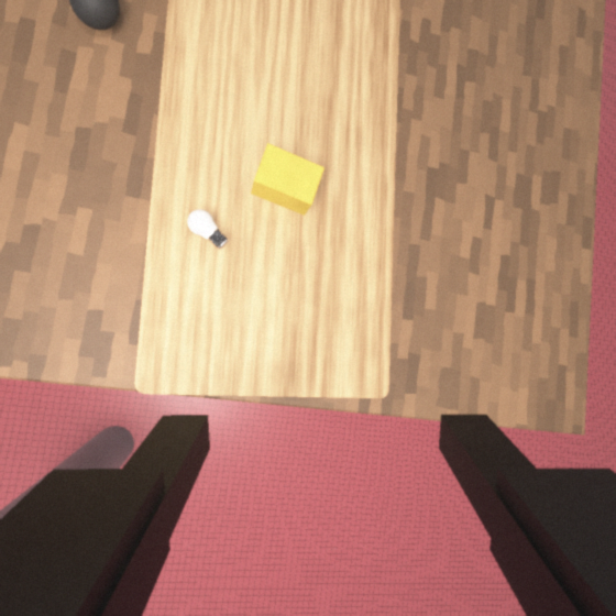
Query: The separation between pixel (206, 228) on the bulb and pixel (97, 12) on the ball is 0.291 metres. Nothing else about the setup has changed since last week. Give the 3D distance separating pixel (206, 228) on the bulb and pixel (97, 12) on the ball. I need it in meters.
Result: 0.291
